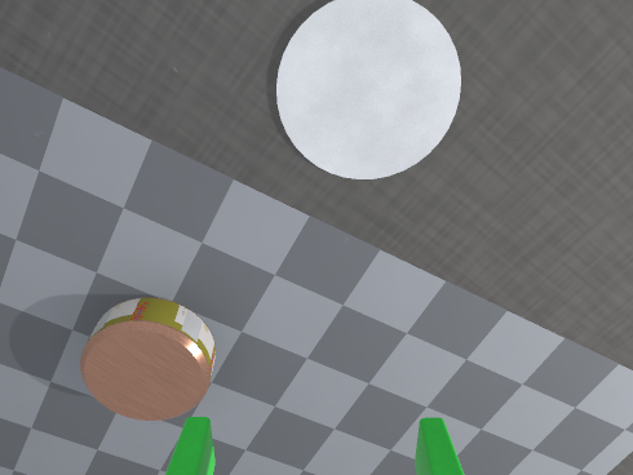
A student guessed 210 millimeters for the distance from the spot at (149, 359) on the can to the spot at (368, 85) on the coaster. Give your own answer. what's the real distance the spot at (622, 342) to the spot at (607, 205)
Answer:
117 millimeters
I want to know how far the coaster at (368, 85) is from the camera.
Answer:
302 millimeters
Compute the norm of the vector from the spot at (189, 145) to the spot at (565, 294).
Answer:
273 millimeters
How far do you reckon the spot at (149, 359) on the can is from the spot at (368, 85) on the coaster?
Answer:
218 millimeters
